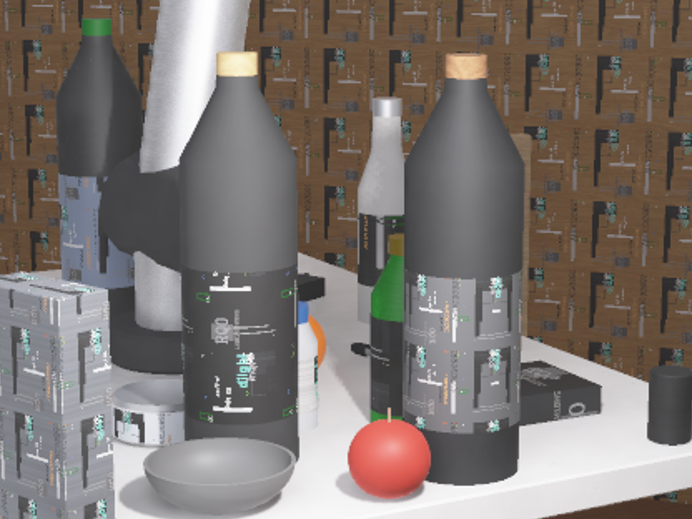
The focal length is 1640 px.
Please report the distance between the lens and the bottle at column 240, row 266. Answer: The depth is 1188 millimetres.
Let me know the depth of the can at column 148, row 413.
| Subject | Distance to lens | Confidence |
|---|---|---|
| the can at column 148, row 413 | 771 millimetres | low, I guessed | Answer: Depth: 1277 millimetres.
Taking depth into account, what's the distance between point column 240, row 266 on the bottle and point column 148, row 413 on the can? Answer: The distance is about 164 millimetres.
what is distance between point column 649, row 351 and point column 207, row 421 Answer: Approximately 2628 millimetres.
